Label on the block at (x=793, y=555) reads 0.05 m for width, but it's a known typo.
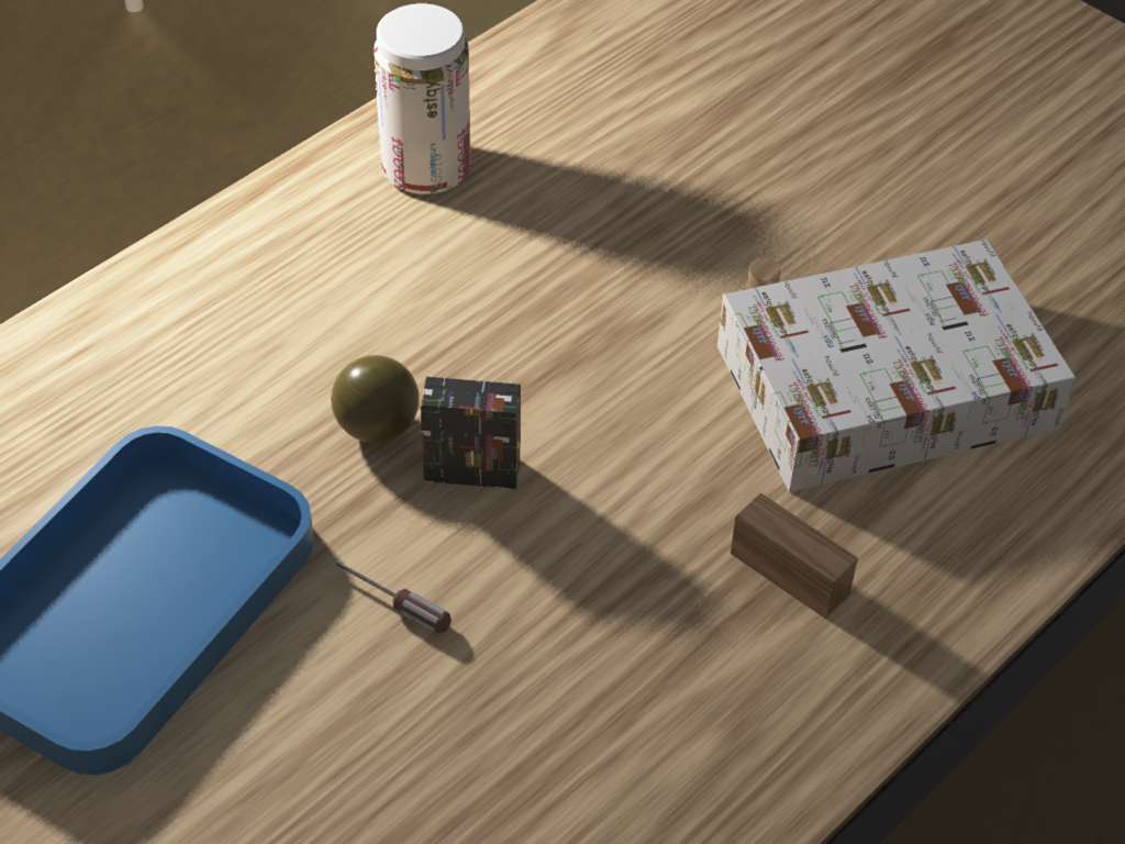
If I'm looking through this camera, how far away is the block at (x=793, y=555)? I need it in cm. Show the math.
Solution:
Actual span ≈ 5.0 cm
Opposite edges: (774, 583), (811, 527)
Apparent span = sqrt((811 - 774)^2 + (583 - 527)^2) = 67 px
Focal length ≈ 1990 px
Depth = focal length * actual span / apparent span = 1990 * 5.0 / 67 = 148.5 cm
